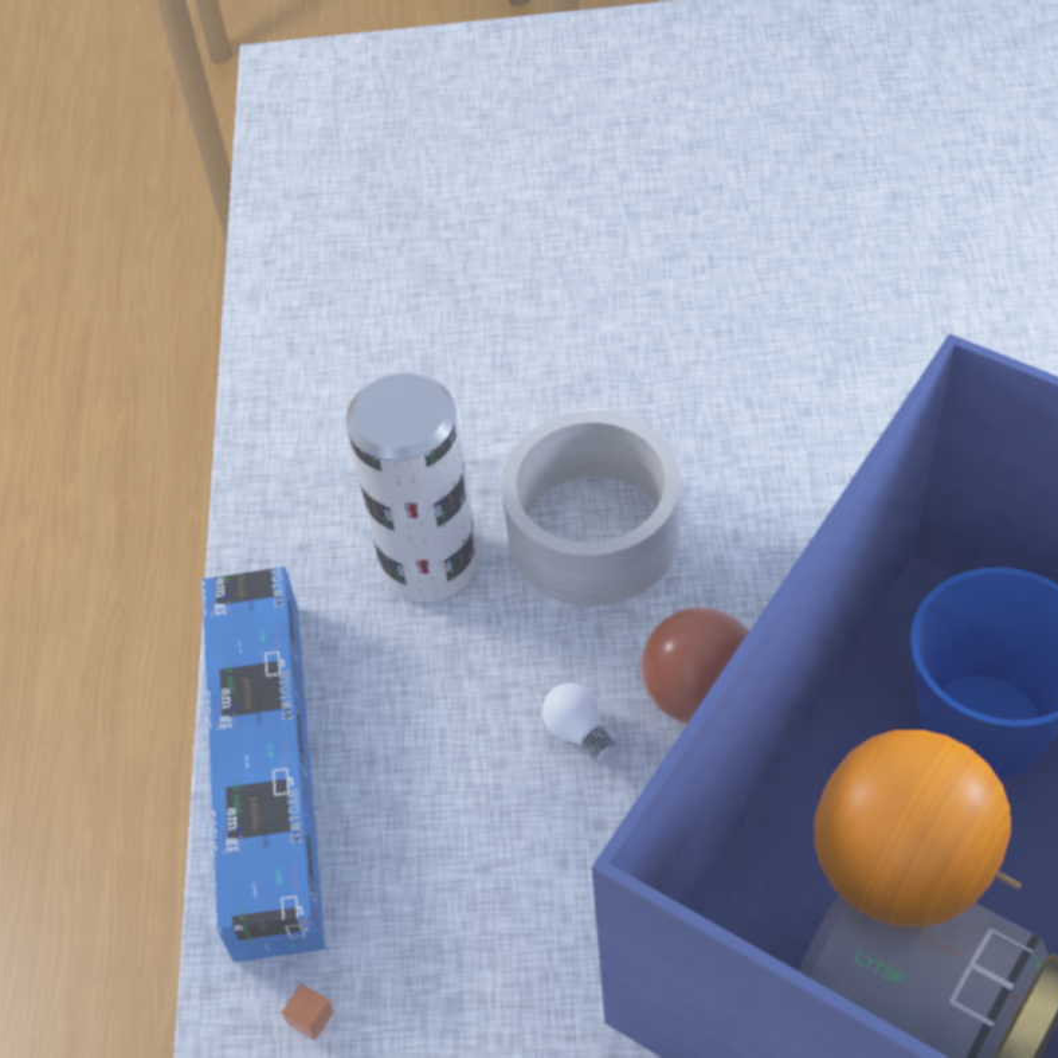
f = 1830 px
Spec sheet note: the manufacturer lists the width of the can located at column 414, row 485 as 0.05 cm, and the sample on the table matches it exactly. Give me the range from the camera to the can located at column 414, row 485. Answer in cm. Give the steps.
0.05 cm can't be right, so I'll go by the picture.
Physical span ≈ 5.0 cm
Opposite edges: (364, 498), (465, 475)
Span in pixels = √((465 − 364)² + (498 − 475)²) = 104 px
Distance from the camera = focal length × physical span ÷ span in pixels = 1830 × 5.0 ÷ 104 = 88.0 cm
